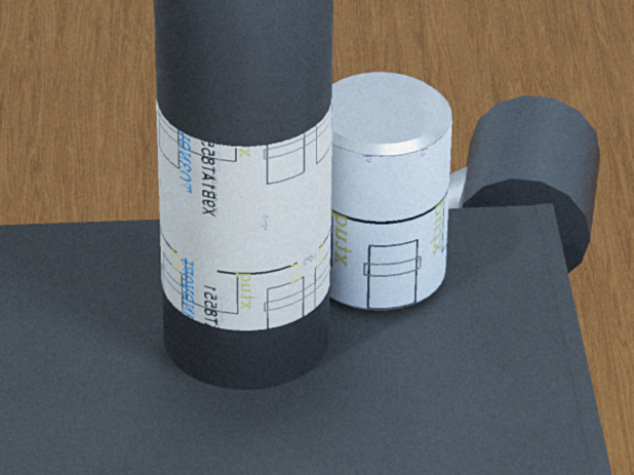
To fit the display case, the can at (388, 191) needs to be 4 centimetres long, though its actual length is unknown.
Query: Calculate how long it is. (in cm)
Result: about 13 centimetres
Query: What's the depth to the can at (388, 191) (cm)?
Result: about 162 centimetres
